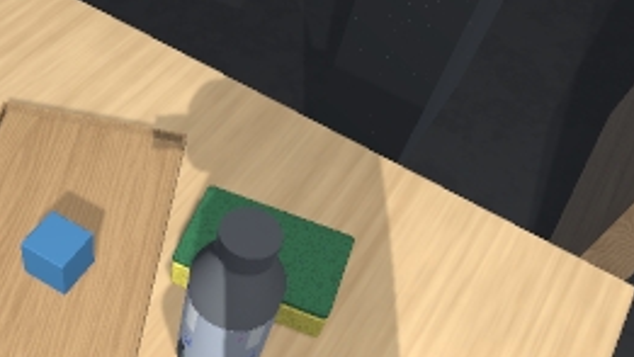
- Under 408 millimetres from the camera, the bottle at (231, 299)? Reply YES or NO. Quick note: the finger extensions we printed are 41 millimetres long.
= YES.
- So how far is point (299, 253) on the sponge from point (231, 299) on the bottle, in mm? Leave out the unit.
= 114
